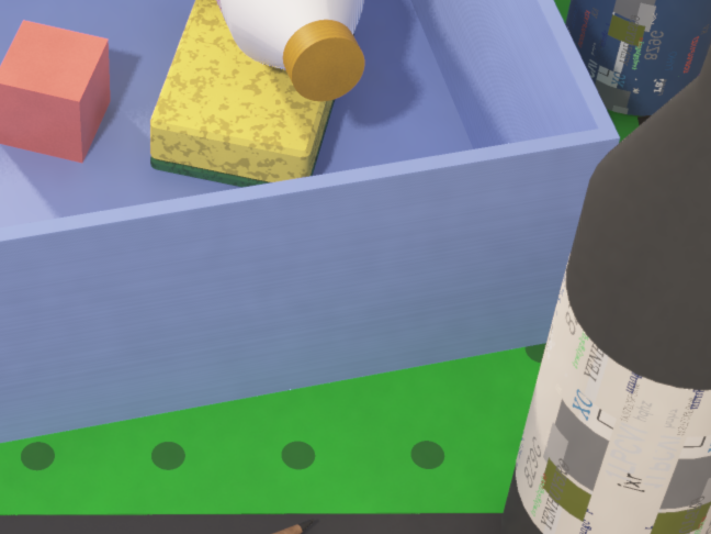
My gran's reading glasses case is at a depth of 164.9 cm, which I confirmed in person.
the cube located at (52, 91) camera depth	80 cm
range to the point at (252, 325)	72.4 cm
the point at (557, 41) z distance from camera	72.6 cm
